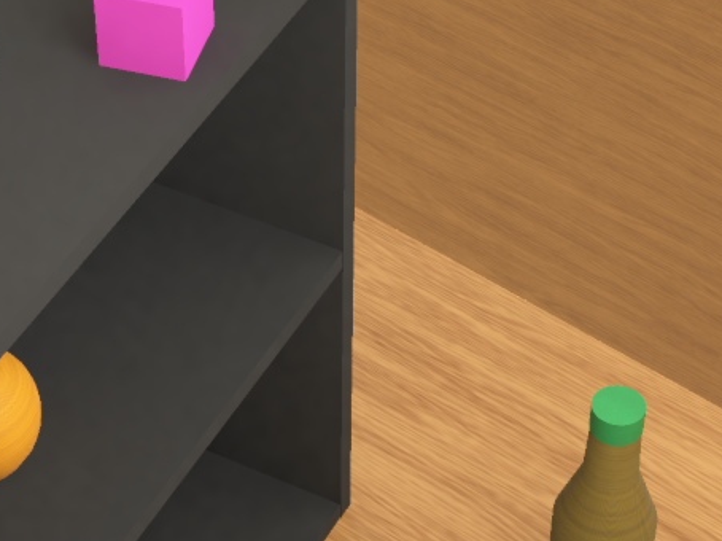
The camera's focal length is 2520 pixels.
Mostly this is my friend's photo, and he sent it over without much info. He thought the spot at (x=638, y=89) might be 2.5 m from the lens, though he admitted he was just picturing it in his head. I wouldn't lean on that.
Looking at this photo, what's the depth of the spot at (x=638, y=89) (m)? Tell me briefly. 3.11 m, roughly.
